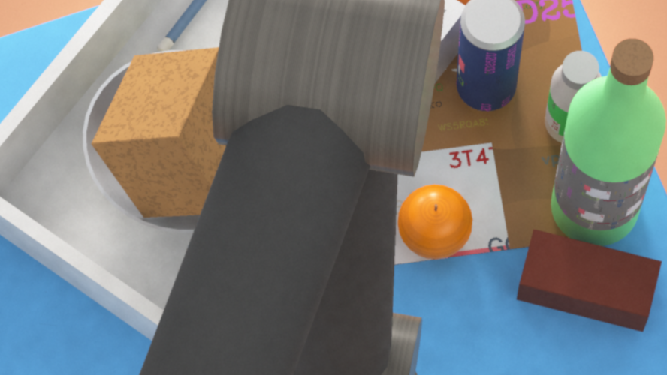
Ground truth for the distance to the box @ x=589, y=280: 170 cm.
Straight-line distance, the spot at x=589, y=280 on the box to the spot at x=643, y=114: 20 cm.
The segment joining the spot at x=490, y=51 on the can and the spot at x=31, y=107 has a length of 39 cm.
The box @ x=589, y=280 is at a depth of 170 cm.
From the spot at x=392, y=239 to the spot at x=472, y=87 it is 46 cm.
